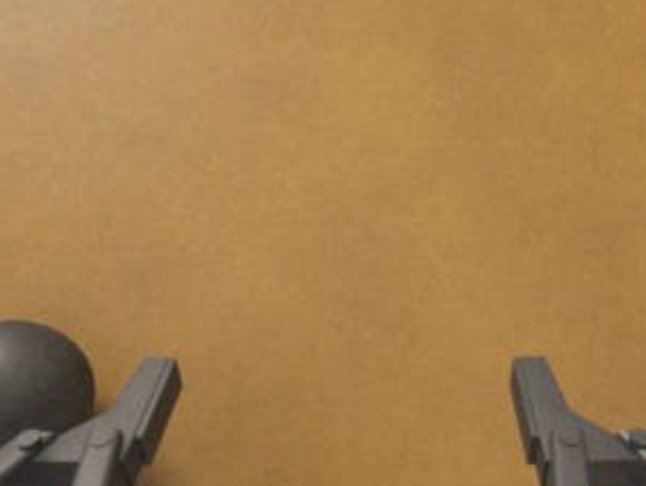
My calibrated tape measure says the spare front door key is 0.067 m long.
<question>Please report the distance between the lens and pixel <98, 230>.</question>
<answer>Its depth is about 0.216 m.</answer>
